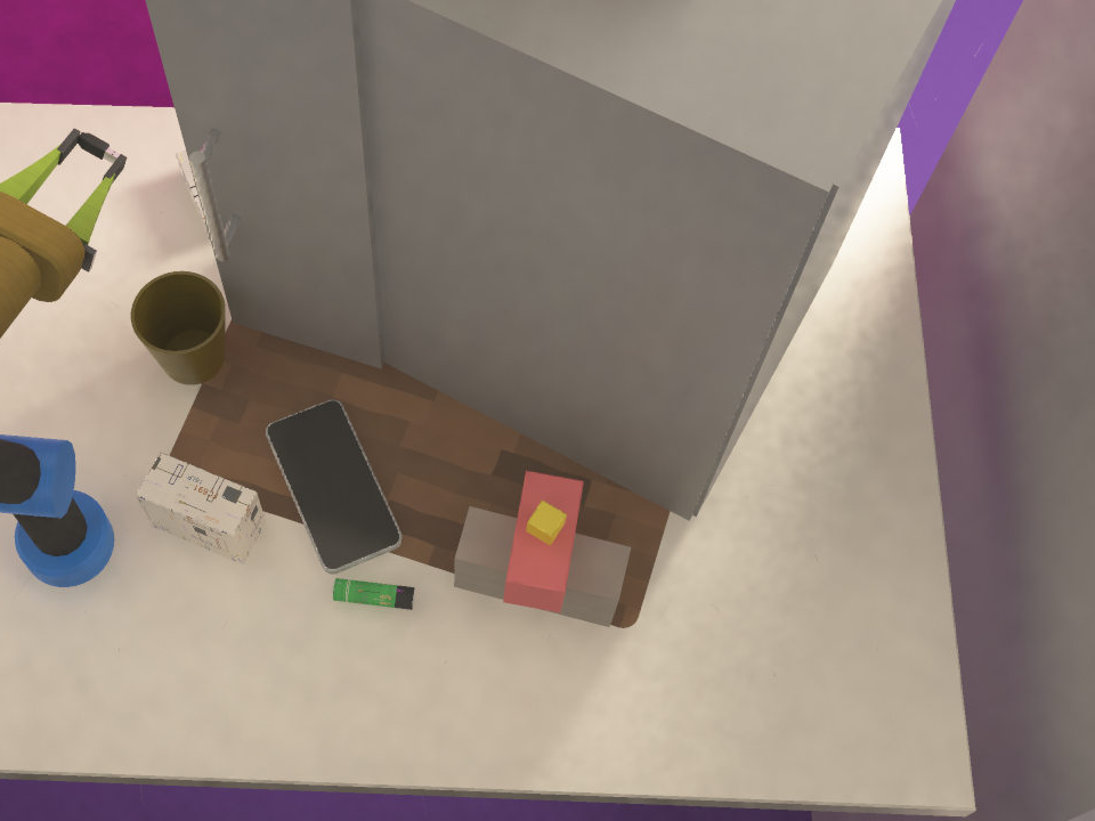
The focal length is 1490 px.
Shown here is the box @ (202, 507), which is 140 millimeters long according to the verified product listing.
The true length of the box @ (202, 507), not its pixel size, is 140 millimeters.
